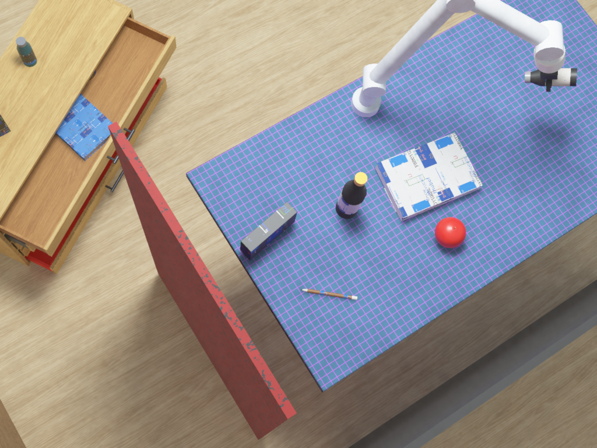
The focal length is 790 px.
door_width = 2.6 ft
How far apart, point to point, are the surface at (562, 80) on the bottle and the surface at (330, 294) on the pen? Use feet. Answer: 2.6
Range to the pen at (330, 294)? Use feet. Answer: 6.6
